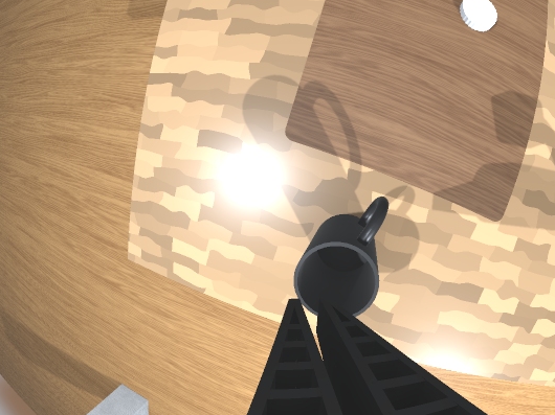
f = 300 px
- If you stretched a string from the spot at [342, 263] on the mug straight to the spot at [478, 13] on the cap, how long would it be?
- Approx. 310 mm
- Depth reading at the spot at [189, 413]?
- Approx. 1448 mm
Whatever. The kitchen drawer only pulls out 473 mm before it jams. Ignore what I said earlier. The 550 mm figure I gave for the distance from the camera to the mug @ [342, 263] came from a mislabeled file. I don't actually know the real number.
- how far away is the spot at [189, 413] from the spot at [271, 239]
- Approx. 1709 mm
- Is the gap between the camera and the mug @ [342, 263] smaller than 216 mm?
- Nope
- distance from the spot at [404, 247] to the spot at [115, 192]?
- Approx. 1331 mm
